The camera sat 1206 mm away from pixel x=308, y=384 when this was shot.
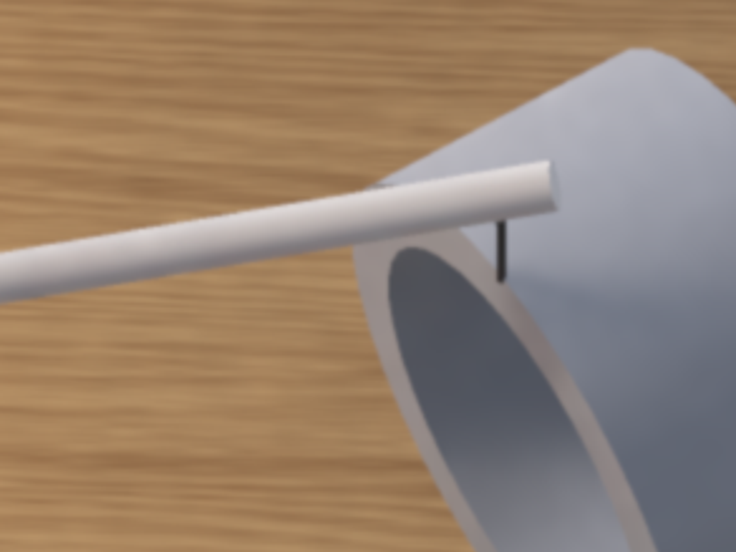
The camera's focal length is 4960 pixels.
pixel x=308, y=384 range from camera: 1206 mm
